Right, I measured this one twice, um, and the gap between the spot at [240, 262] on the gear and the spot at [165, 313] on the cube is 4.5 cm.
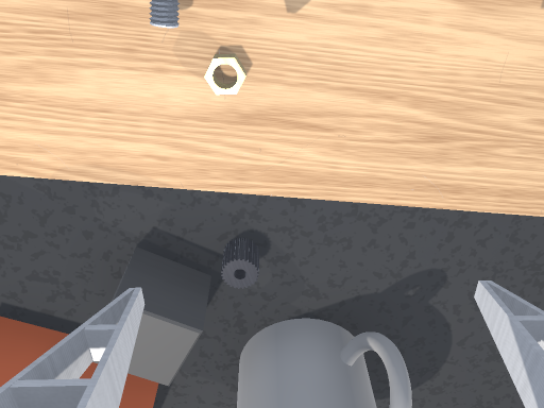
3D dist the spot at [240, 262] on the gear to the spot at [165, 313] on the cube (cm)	4.5
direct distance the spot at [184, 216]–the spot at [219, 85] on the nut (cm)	7.6
